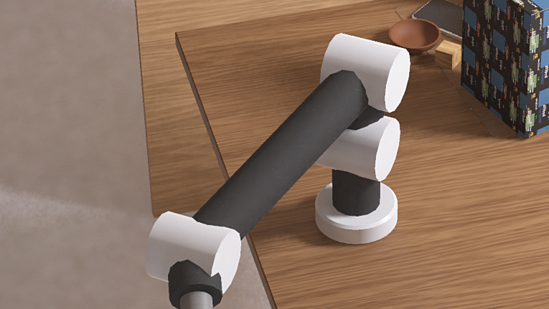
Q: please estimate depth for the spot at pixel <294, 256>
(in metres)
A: 3.2 m
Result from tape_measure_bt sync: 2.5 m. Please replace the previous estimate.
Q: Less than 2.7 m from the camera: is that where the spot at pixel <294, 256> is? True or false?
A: True
